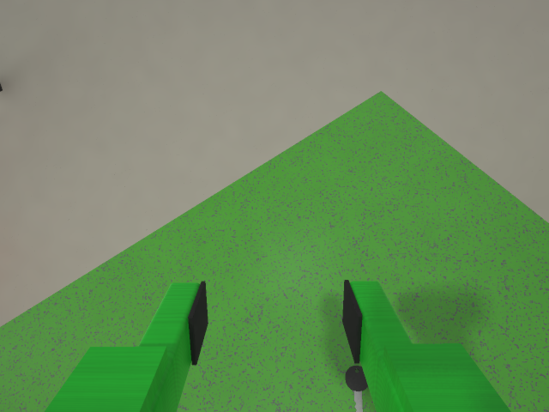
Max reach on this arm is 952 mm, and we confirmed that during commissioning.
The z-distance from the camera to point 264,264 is 501 mm.
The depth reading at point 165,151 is 1869 mm.
